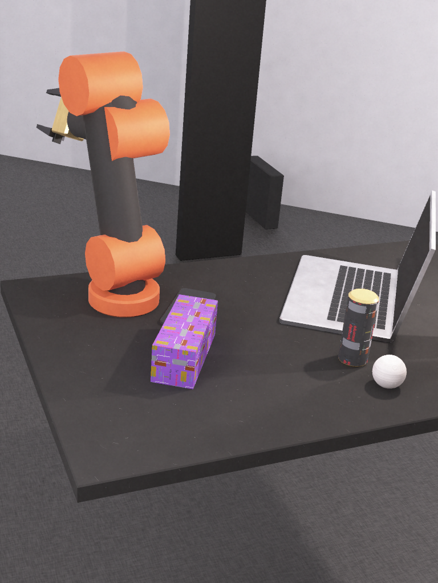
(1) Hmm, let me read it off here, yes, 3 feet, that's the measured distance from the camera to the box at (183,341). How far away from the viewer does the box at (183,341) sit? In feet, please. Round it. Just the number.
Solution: 3
